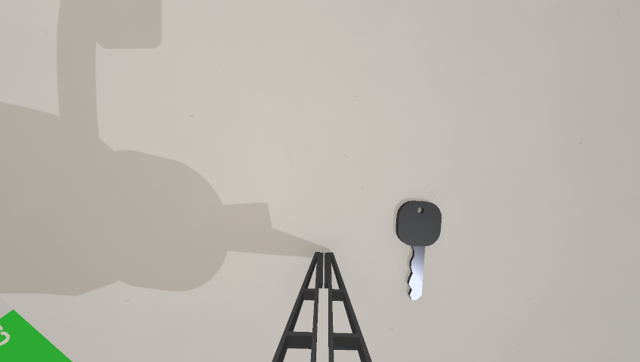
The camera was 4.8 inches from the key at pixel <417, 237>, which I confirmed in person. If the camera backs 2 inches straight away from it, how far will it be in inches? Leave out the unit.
6.8
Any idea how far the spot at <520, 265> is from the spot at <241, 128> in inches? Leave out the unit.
6
